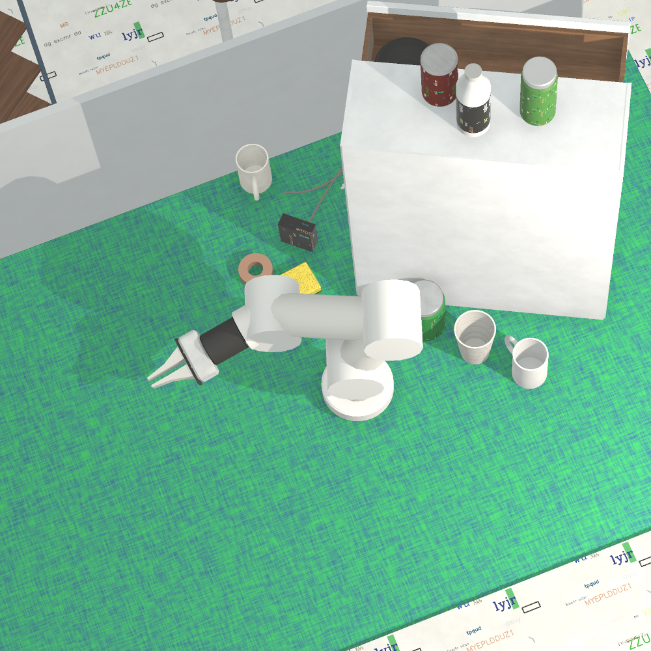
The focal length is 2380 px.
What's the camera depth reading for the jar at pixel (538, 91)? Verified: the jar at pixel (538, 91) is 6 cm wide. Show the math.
Actual size = 6.0 cm (your figure)
Edges: (520, 90), (556, 91)
Size in pixels = sqrt((556 - 520)^2 + (91 - 90)^2) = 36 px
Distance from the camera = focal length * actual size / size in pixels = 2380 * 6.0 / 36 = 396.7 cm
